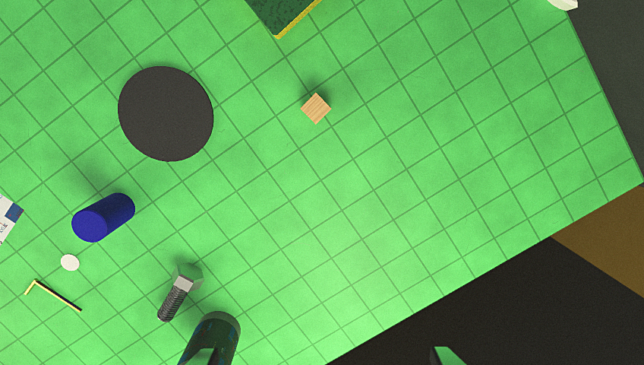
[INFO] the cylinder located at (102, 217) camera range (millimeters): 364
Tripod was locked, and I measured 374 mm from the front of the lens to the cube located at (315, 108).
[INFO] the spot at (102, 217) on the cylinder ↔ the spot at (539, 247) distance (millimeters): 921
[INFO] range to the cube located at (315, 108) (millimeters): 374
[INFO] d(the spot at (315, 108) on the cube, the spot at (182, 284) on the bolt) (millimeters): 244
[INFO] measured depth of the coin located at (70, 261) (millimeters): 438
